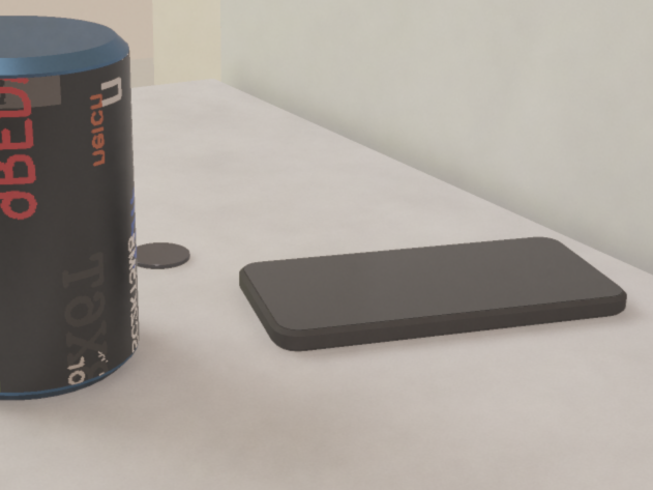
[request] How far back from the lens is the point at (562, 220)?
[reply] 21 inches
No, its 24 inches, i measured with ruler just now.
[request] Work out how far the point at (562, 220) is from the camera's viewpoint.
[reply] 24 inches
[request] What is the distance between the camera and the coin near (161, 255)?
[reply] 21 inches
